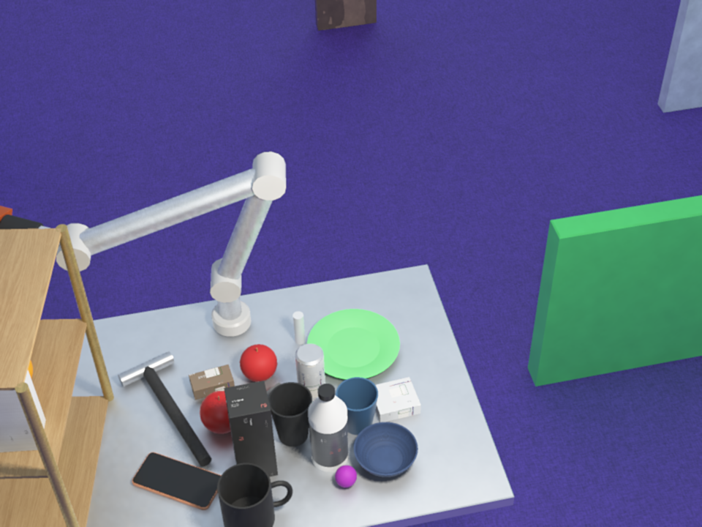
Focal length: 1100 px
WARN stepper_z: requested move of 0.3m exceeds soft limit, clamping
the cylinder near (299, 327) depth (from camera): 2.19m
